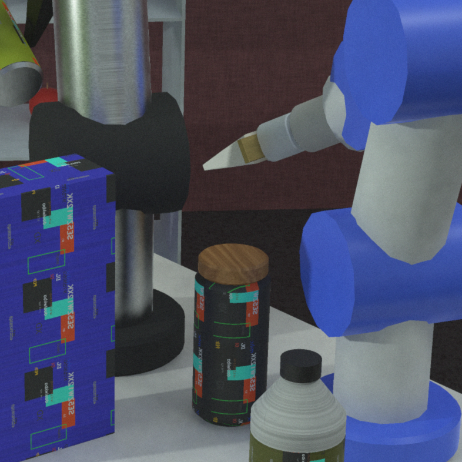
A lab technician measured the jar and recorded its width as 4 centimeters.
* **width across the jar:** 4 centimeters
